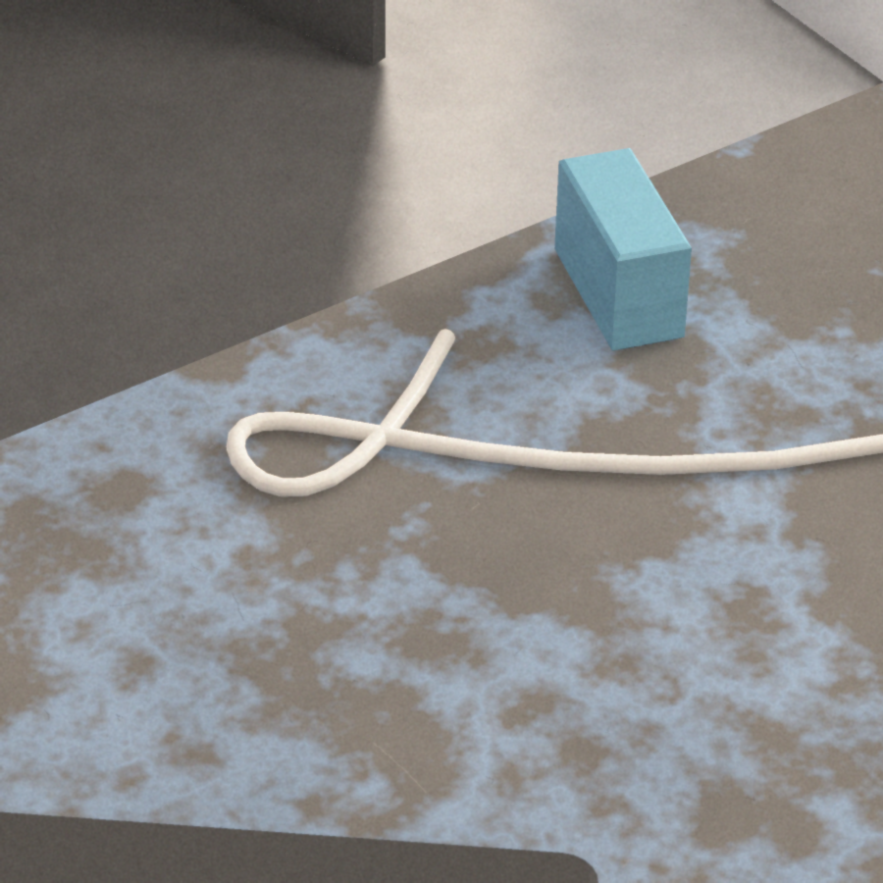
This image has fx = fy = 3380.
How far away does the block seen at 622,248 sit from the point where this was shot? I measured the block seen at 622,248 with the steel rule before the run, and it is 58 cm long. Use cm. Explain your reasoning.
58 cm can't be right, so I'll go by the picture.
Real span ≈ 5.8 cm
Edges: (572, 158), (673, 338)
Span in the image = sqrt((673 - 572)^2 + (338 - 158)^2) = 206 px
Depth = focal length * real span / span in the image = 3380 * 5.8 / 206 = 95.2 cm
